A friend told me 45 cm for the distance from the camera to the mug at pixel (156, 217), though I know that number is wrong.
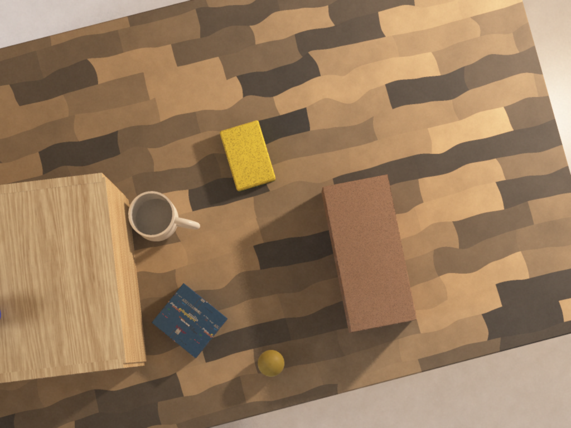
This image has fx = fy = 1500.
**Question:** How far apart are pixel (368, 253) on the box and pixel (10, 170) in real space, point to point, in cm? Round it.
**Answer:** 56

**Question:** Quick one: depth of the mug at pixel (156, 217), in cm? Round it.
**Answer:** 227

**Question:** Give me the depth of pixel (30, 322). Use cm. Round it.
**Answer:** 196

